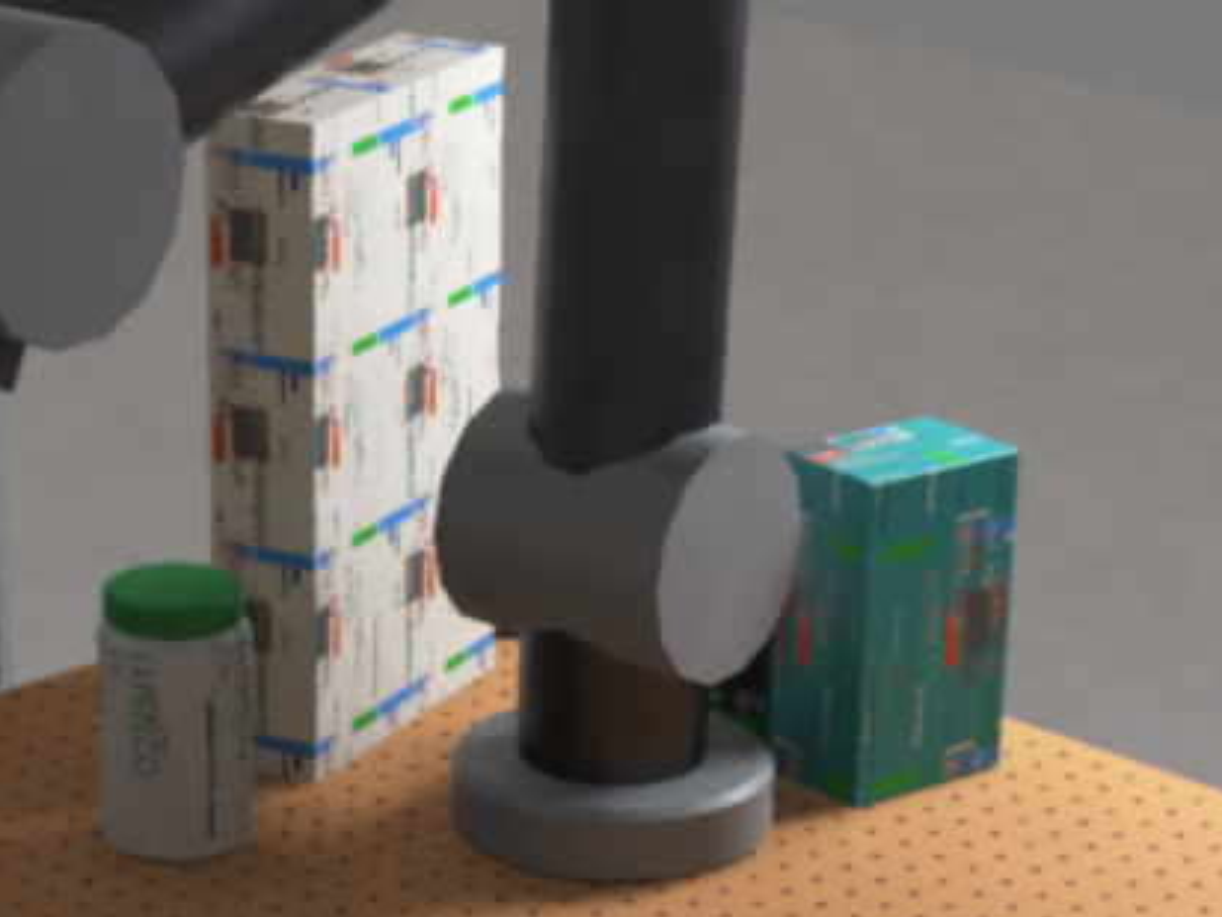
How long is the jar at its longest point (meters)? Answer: 0.13
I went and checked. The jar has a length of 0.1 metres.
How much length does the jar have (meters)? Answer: 0.1
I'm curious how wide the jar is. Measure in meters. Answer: 0.05
